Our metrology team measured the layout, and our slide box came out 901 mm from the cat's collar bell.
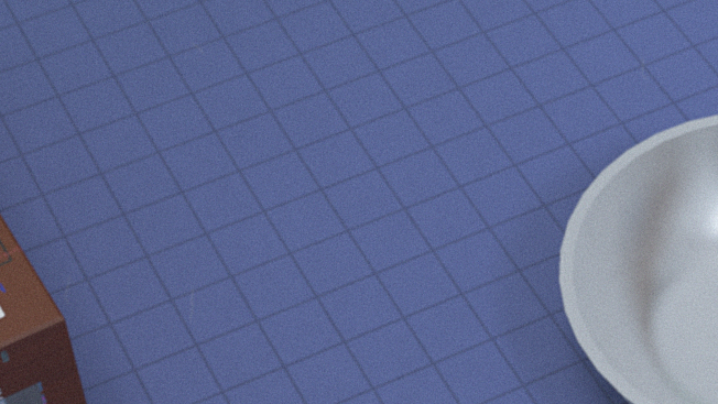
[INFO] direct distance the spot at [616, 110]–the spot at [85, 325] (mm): 151
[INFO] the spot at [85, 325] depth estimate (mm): 522
